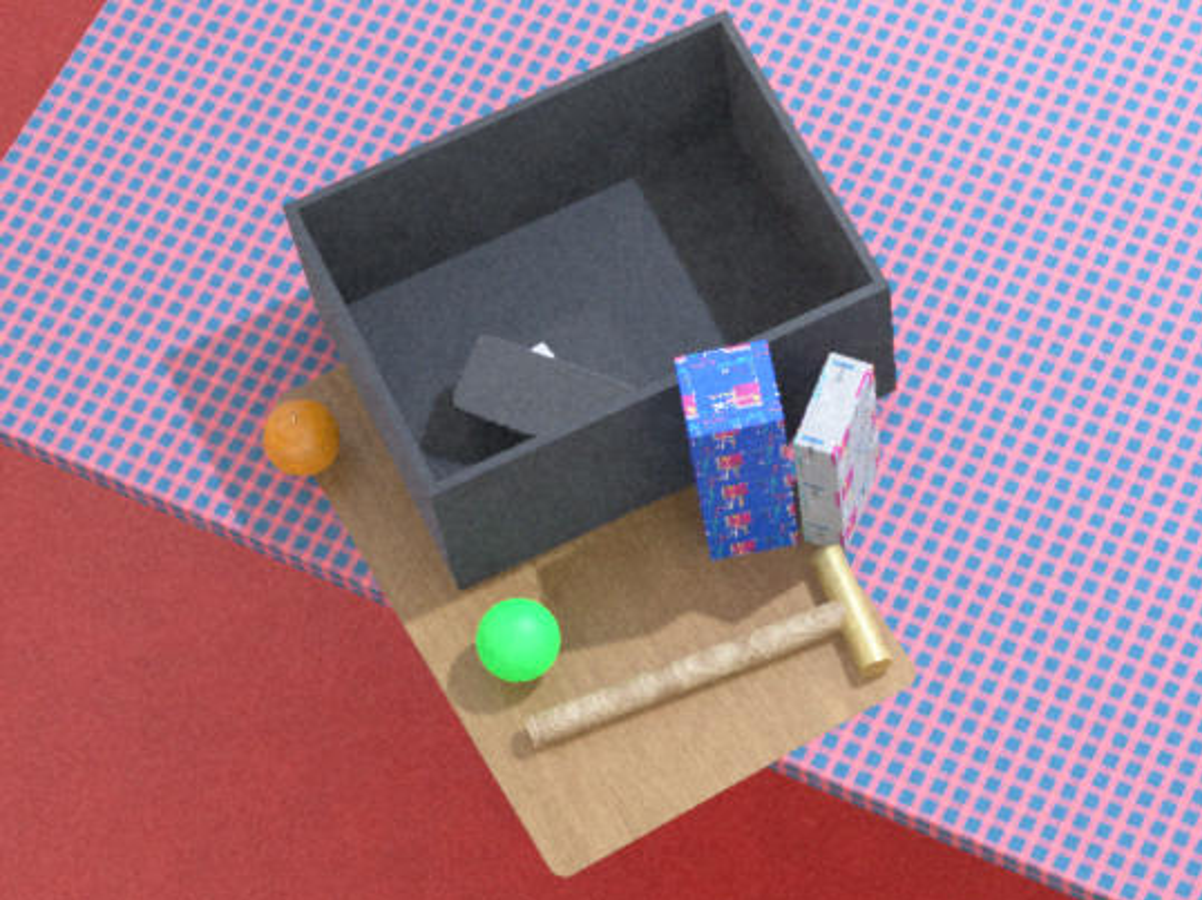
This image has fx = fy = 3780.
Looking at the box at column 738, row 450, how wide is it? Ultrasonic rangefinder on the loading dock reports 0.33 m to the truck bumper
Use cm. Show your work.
Distance: about 291.9 cm
Endpoints: (691, 458), (785, 442)
Span in the image = sqrt((785 - 691)^2 + (458 - 442)^2) = 95 px
True span = distance * span in the image / focal length = 291.9 * 95 / 3780 = 7.3 cm
